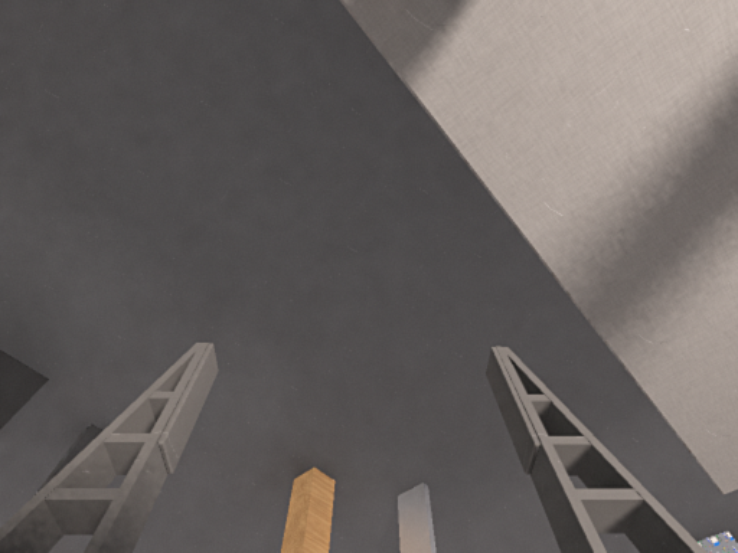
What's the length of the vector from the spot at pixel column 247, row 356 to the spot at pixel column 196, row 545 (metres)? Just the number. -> 1.219
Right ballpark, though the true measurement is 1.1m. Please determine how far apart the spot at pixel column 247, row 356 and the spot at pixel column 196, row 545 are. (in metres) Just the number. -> 1.1
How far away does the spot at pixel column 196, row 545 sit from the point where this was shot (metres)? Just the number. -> 1.771
